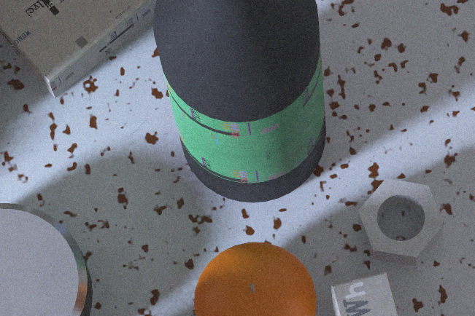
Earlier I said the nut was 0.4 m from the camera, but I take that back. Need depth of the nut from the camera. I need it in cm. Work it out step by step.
Physical size ≈ 4.4 cm
Edge pixels: (358, 215), (443, 229)
Size in the image = sqrt((443 - 358)^2 + (229 - 215)^2) = 86 px
Focal length ≈ 2880 px
Depth = focal length * physical size / size in the image = 2880 * 4.4 / 86 = 147.3 cm
